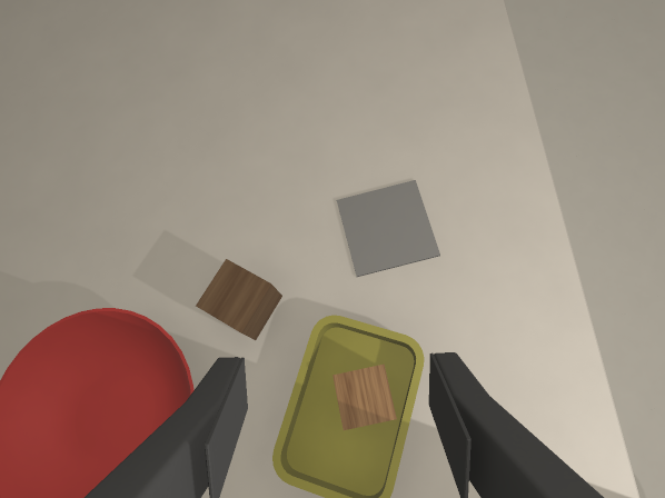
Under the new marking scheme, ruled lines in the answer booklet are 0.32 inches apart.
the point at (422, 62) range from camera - 21 inches
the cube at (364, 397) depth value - 15 inches
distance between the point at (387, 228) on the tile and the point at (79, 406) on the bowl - 13 inches
